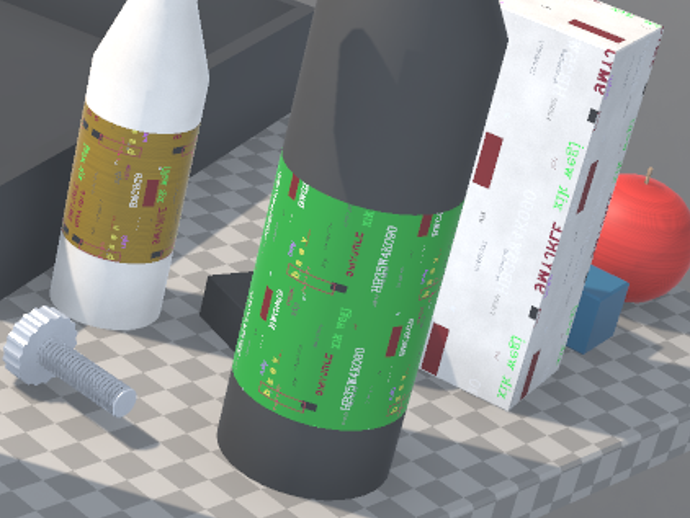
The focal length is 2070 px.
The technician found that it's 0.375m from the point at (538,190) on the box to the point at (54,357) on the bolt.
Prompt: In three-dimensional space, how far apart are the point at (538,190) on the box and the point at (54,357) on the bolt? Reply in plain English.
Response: Based on your figure, 0.375m.

